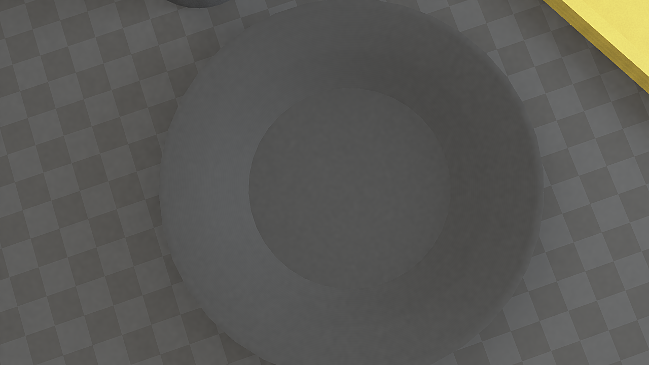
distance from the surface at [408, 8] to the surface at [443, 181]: 8.2 cm
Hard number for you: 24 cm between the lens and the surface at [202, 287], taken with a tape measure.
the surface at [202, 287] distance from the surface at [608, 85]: 21.5 cm
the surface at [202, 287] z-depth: 24 cm
